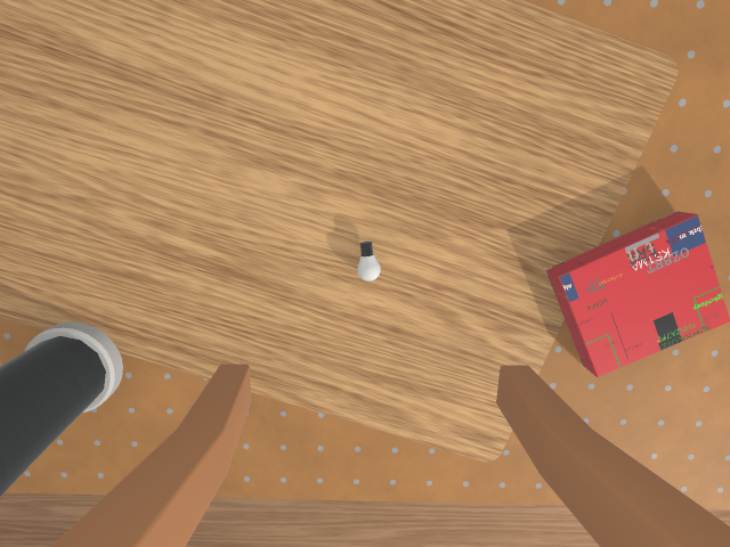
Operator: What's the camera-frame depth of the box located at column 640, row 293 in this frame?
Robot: 0.435 metres
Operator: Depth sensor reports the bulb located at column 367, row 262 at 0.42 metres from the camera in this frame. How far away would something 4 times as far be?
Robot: 1.68 metres
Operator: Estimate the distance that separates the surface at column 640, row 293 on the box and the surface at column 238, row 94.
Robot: 0.398 metres
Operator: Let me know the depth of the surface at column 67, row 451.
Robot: 0.469 metres
